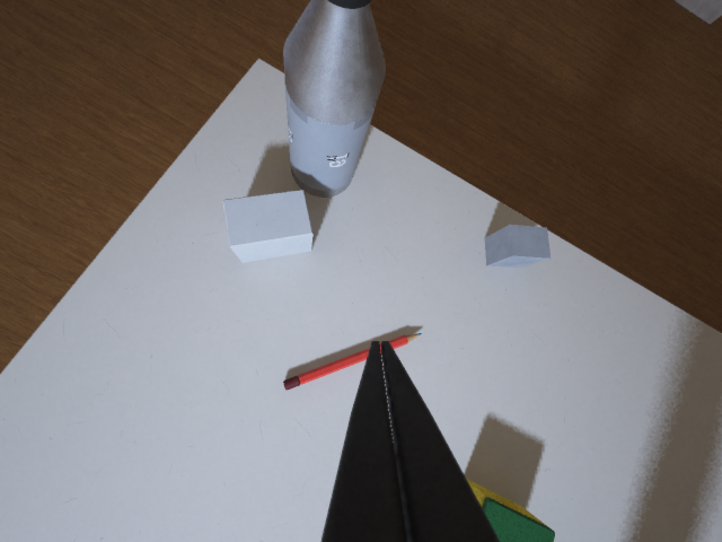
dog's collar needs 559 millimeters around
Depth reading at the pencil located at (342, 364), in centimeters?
27.5
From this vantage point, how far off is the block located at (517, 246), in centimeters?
29.2
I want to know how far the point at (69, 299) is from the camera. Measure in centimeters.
25.4
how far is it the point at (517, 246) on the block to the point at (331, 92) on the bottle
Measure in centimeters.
21.4
